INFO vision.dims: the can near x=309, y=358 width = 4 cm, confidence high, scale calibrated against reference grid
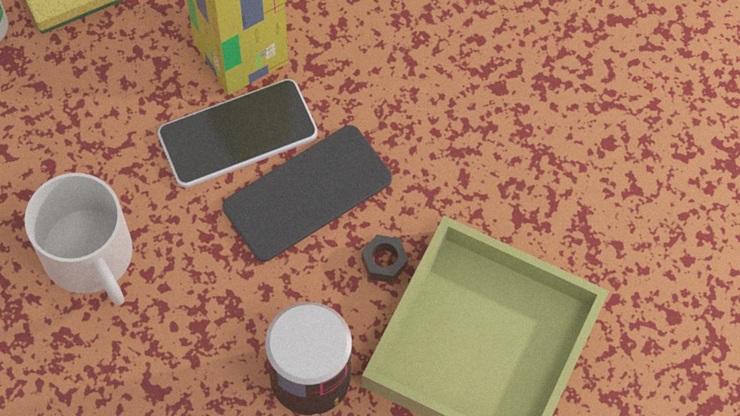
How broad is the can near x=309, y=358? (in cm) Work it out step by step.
Actual size = 4.0 cm (your figure)
Answer: 4.0 cm
